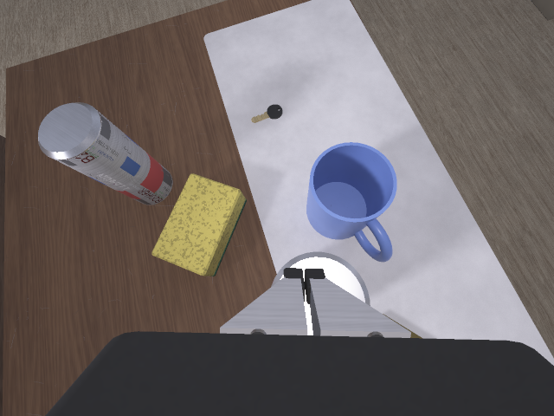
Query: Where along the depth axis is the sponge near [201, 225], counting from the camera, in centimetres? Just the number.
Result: 27.5
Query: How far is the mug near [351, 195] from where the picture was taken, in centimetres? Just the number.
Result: 30.4
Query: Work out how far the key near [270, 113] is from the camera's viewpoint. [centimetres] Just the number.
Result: 34.4
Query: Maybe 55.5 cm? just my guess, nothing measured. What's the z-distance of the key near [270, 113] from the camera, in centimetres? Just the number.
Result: 34.4
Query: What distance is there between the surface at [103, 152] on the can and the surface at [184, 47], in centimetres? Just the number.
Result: 27
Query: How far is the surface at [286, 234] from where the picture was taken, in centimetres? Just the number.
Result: 30.1
